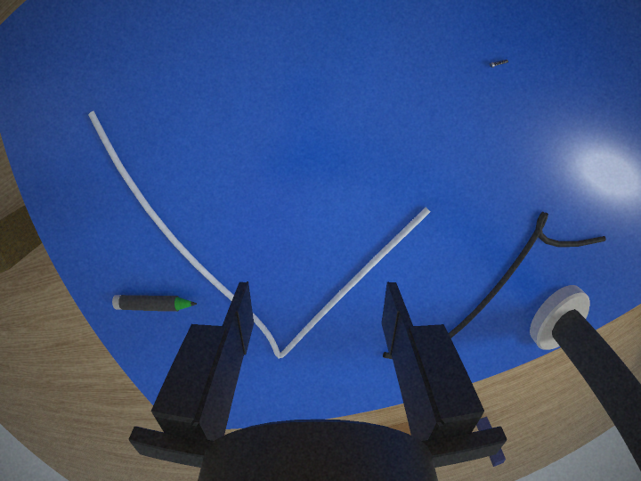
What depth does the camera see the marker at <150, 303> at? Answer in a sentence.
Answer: Along the camera's viewing axis, the marker at <150, 303> is 10.2 inches out.
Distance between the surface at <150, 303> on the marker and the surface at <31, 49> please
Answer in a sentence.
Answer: The direct distance between the surface at <150, 303> on the marker and the surface at <31, 49> works out to 10.5 inches.
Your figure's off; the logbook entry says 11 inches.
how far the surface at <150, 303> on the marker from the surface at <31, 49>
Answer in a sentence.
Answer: The distance from the surface at <150, 303> on the marker to the surface at <31, 49> is 11 inches.
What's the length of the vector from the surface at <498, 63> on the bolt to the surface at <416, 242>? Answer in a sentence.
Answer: The 3D distance between the surface at <498, 63> on the bolt and the surface at <416, 242> comes to 6.7 inches.
